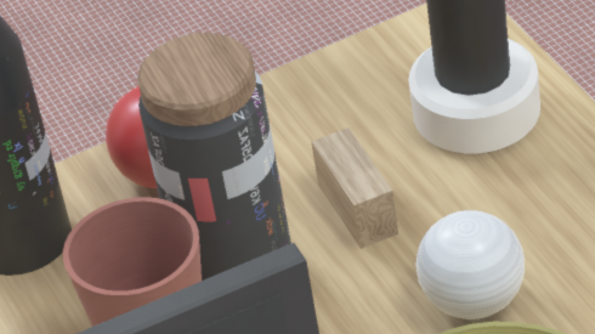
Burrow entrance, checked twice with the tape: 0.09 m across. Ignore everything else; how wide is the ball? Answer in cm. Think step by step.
Depth ≈ 118.0 cm
Opposite edges: (417, 264), (523, 264)
Apparent size = 523 - 417 = 106 px
Focal length ≈ 2240 px
Real size = depth · apparent size / focal length = 118.0 · 106 / 2240 = 5.6 cm
